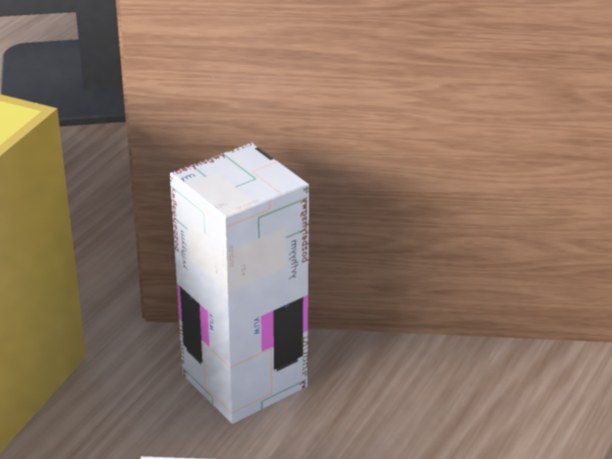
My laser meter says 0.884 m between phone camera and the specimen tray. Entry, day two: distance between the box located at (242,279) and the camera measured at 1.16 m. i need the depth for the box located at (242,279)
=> The camera is 1.16 m from the box located at (242,279).
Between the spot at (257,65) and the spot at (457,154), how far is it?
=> It comes to 0.203 m.
